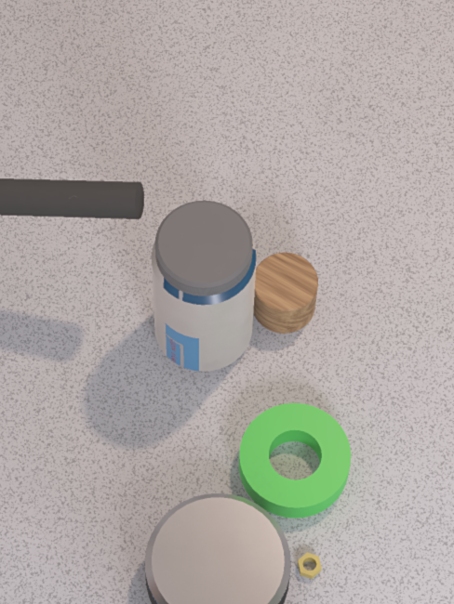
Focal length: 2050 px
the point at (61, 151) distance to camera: 1340 millimetres
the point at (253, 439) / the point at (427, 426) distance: 111 millimetres
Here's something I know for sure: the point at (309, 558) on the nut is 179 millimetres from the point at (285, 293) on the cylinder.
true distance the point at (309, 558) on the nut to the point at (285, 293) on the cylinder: 179 millimetres
